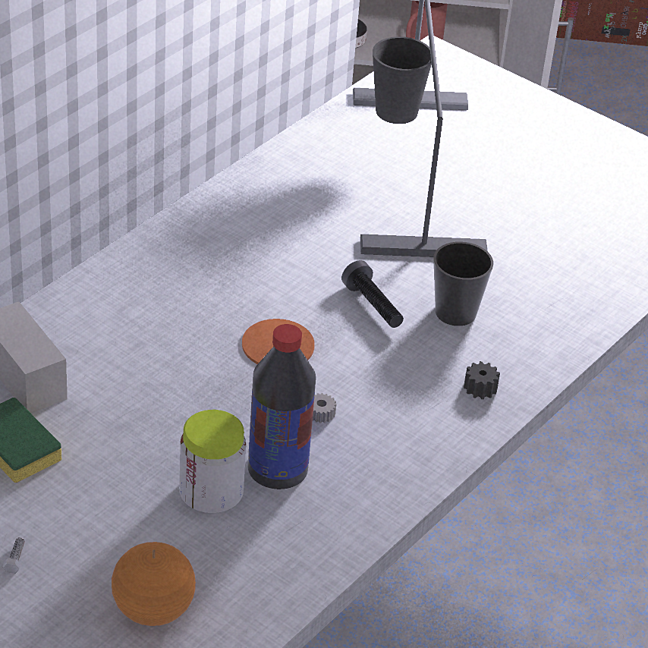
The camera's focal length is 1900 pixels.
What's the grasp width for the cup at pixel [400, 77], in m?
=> 0.07m
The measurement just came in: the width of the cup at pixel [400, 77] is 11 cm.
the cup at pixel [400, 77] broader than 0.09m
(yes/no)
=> yes
